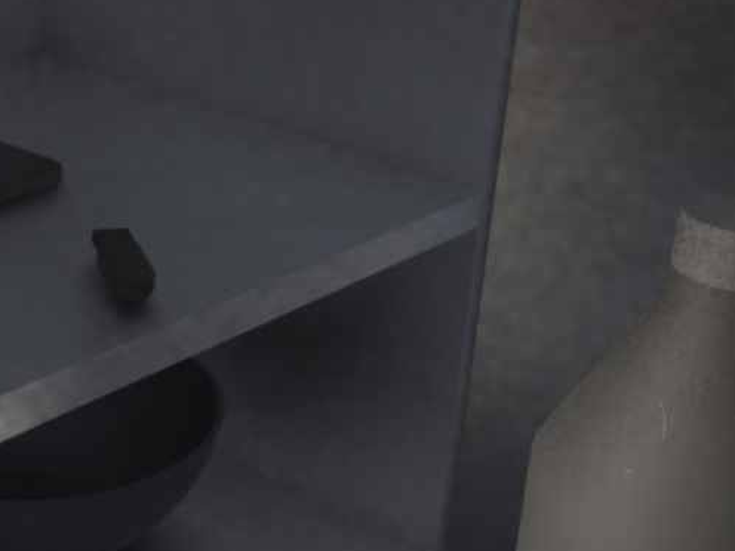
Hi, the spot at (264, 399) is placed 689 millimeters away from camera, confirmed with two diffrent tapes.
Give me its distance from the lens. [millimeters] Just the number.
689
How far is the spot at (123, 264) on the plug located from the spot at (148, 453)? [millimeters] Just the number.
234
